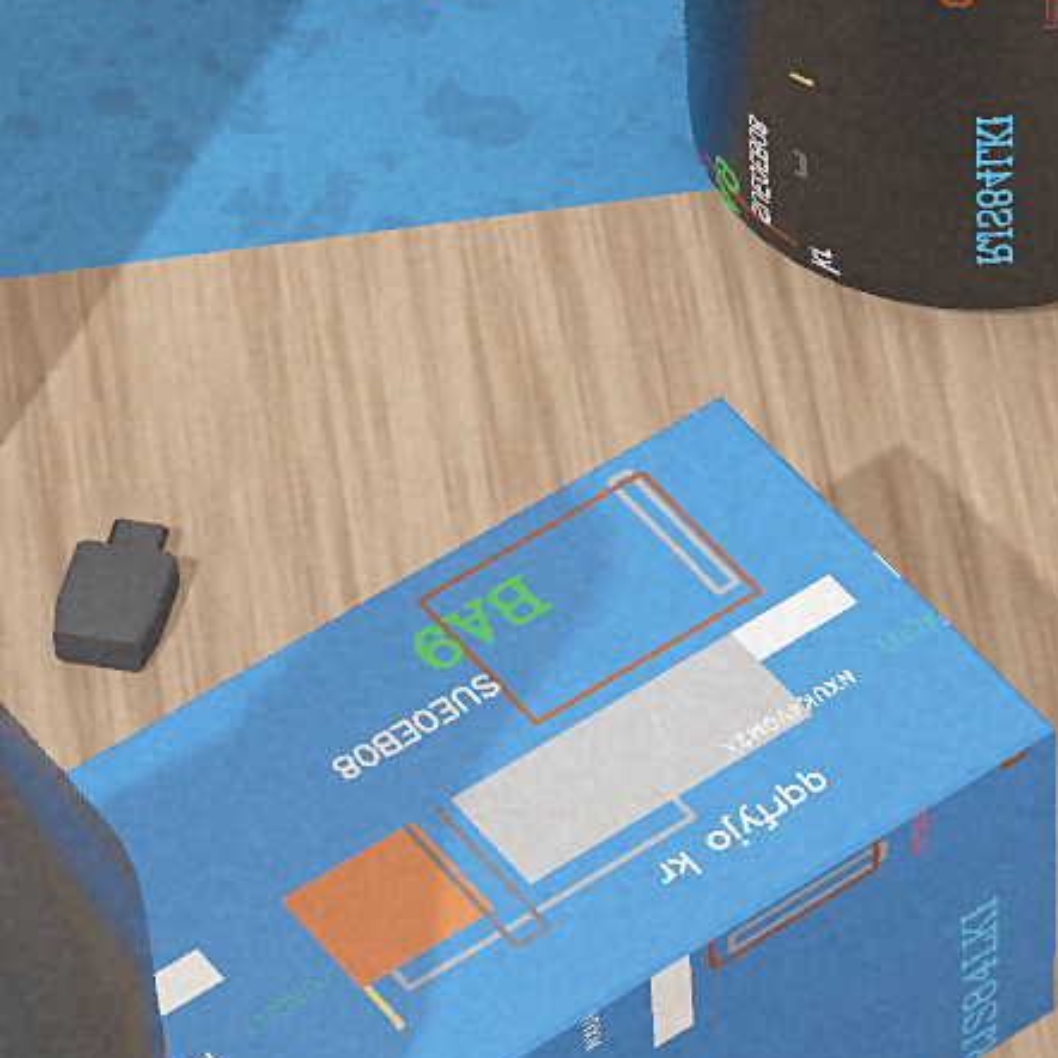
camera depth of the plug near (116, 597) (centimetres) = 109
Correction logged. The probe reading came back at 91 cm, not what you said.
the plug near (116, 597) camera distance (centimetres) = 91
